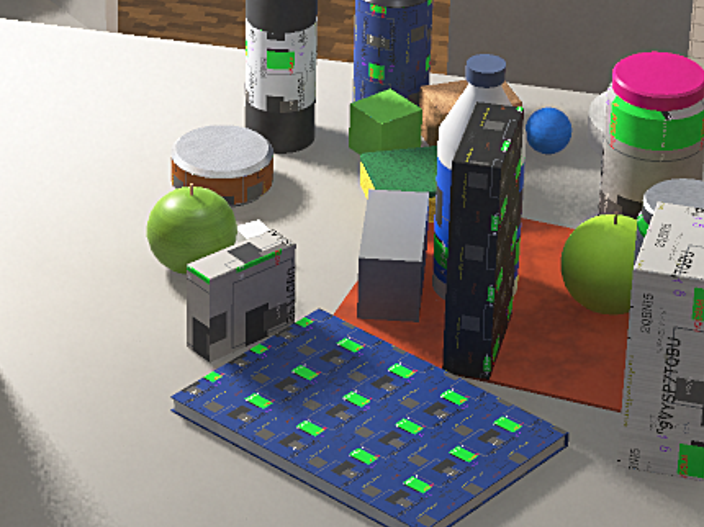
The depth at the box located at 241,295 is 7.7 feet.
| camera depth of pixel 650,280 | 7.1 feet |
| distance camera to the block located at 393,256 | 7.8 feet |
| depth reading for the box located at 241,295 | 7.7 feet |
